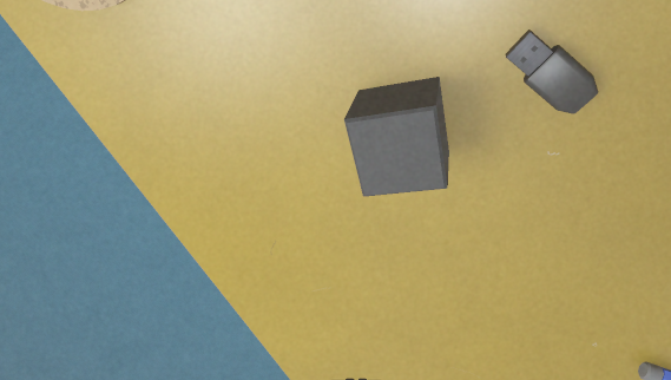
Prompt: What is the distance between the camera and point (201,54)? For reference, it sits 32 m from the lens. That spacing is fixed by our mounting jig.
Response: Roughly 0.215 m. The 32 m figure must have the wrong number or unit.

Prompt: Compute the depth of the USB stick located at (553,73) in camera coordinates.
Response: Approximately 0.18 m.

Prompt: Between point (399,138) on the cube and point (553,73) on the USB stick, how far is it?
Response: Approximately 0.064 m.

